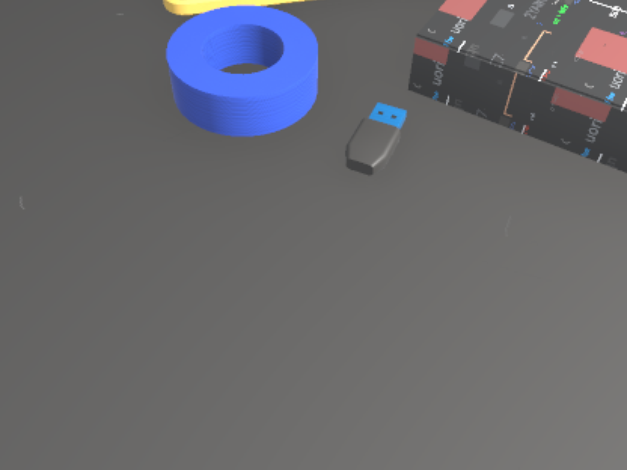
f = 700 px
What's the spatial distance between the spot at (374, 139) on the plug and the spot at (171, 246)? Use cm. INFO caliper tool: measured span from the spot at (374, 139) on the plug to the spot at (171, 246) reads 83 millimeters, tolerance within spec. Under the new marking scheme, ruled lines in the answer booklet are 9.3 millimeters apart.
8.3

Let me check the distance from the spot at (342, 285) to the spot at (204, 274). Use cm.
4.5

